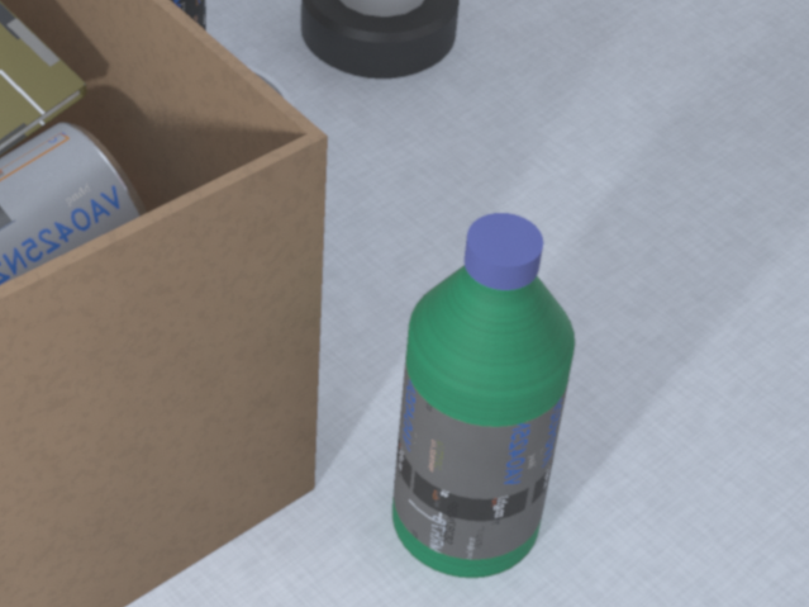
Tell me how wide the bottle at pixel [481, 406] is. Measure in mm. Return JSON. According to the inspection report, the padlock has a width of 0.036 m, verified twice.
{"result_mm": 66}
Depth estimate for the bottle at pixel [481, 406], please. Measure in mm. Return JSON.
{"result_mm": 662}
